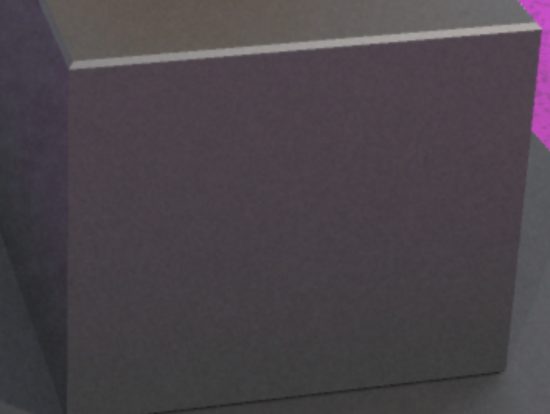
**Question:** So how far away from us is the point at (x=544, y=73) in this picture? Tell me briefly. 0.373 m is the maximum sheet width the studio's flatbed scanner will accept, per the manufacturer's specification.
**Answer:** Somewhere near 0.547 m.

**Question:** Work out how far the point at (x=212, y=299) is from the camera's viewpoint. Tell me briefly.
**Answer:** Approximately 0.376 m.

